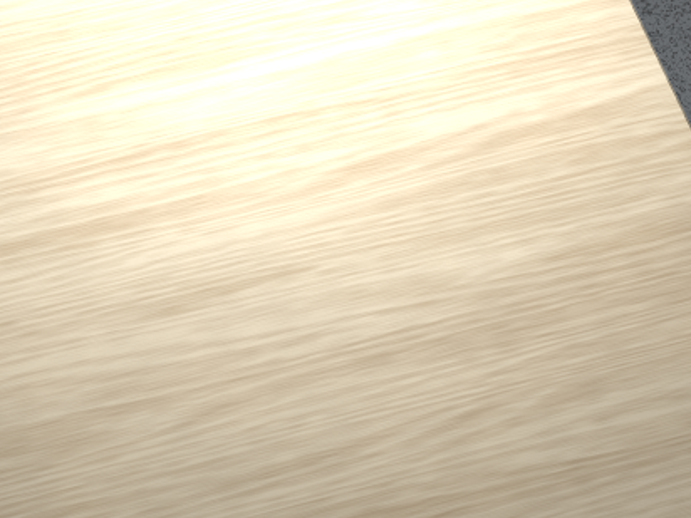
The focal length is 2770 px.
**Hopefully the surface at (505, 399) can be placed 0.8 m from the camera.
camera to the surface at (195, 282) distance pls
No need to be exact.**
1.3 m.

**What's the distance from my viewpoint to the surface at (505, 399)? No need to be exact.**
1.3 m.

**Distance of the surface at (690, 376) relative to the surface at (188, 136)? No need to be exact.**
0.3 m.

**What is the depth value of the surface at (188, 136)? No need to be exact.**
1.4 m.

